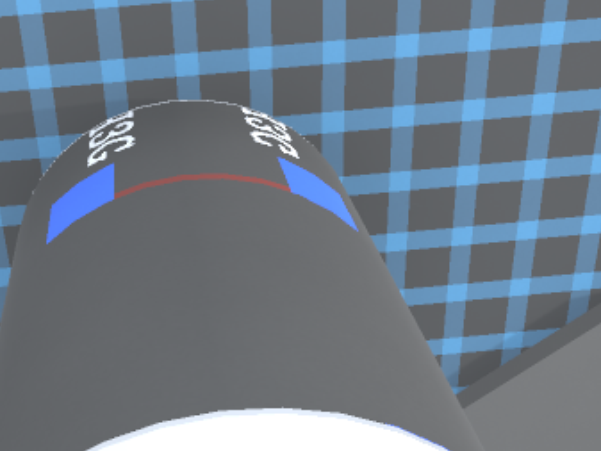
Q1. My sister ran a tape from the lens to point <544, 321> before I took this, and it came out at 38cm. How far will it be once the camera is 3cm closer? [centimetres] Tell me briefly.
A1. Going by the figure you gave, it's 35cm.

